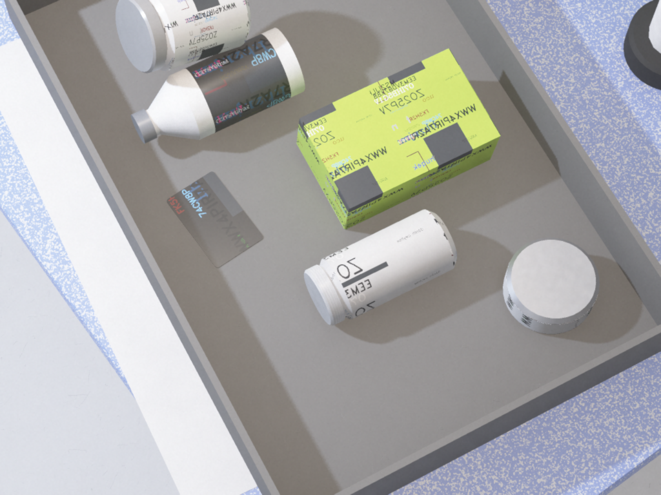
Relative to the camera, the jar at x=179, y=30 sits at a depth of 1.45 m.
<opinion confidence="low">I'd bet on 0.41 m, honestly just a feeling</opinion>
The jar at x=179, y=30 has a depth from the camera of 1.45 m.
